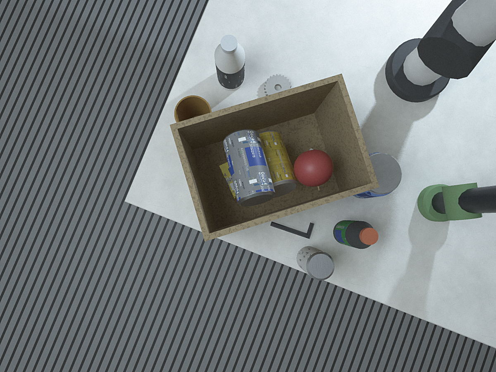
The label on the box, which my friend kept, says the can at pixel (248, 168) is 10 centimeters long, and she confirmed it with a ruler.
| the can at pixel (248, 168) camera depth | 51.1 centimeters. |
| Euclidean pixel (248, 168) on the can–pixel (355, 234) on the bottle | 18.3 centimeters. |
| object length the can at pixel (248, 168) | 10 centimeters. |
